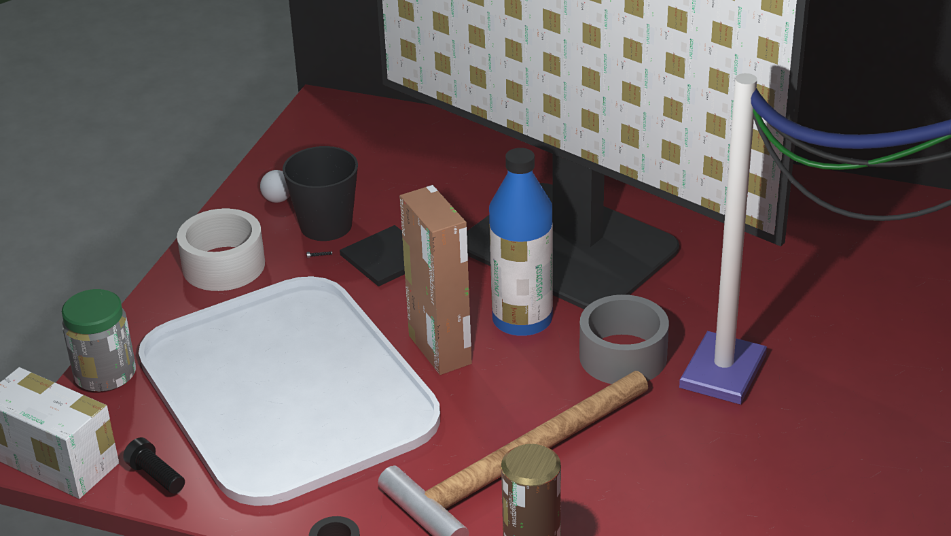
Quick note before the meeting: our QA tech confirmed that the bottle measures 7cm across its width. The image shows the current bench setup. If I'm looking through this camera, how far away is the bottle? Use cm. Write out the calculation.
Actual size ≈ 7.0 cm, as given
Opposite edges: (490, 241), (551, 241)
Size in pixels = 551 − 490 = 61 px
Focal length ≈ 1690 px
Distance from the camera = focal length × actual size ÷ size in pixels = 1690 × 7.0 ÷ 61 = 193.9 cm
